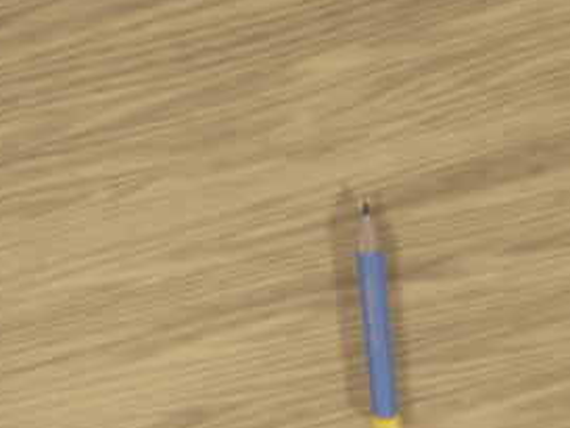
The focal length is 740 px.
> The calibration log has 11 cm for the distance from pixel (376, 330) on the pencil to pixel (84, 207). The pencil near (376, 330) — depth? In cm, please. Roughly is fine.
25 cm.
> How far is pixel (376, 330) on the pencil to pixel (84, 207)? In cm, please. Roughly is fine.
11 cm, going by the figure you gave.
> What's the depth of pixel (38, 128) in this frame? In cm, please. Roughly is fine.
26 cm.
